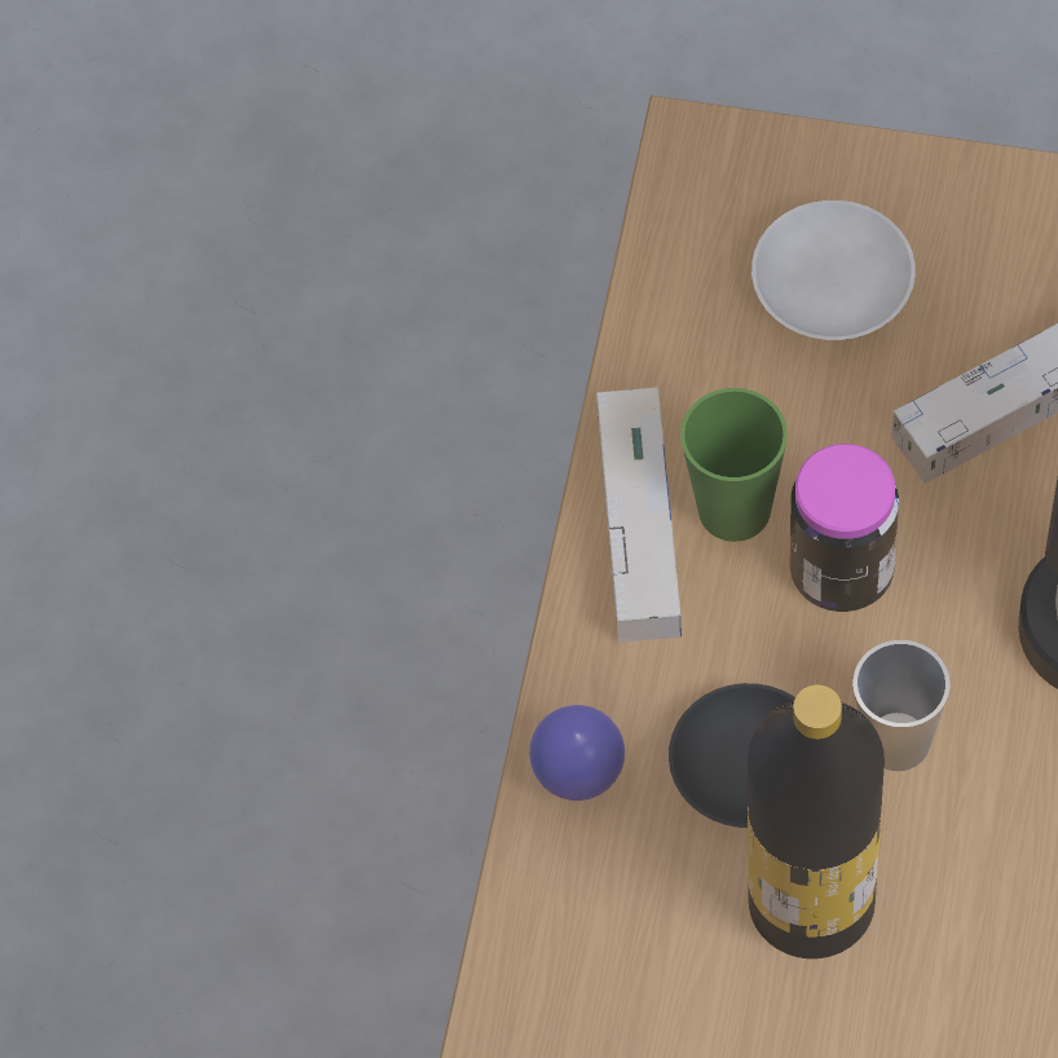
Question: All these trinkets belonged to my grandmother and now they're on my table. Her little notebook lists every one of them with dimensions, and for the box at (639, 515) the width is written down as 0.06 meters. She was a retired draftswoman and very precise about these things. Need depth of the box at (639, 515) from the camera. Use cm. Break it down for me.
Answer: Actual span ~ 6.0 cm (given)
Endpoints: (607, 517), (670, 511)
Span in the image = sqrt((670 - 607)**2 + (517 - 511)**2) = 63 px
Focal length ~ 4190 px
Depth = focal length * actual span / span in the image = 4190 * 6.0 / 63 = 399.0 cm
